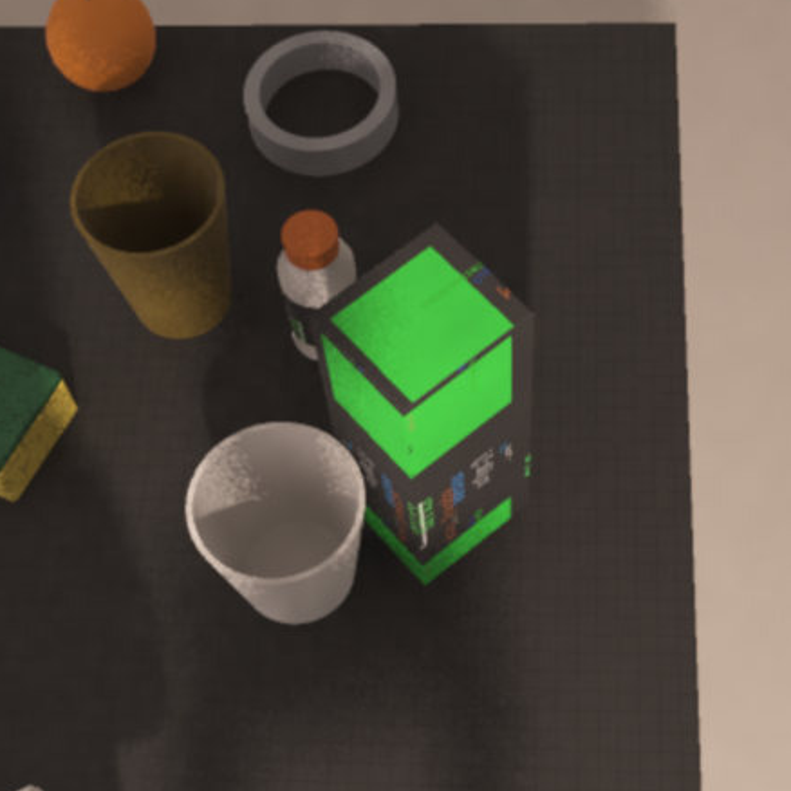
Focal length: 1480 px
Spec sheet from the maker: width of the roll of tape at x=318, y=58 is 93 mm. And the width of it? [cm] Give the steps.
True span ≈ 9.3 cm, as given
There's nothing to calculate: the width is 9.3 cm.
